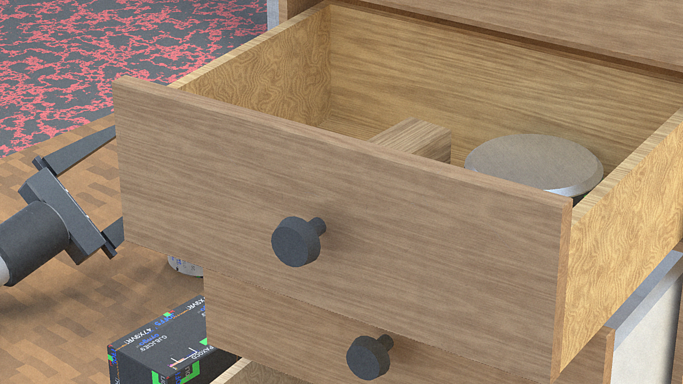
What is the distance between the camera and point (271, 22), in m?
2.105
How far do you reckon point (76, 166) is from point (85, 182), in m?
0.045
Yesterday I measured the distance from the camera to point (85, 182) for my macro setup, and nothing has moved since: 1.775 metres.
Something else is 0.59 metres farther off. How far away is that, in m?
2.365
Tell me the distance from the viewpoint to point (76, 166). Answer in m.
1.812
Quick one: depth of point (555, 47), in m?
1.163
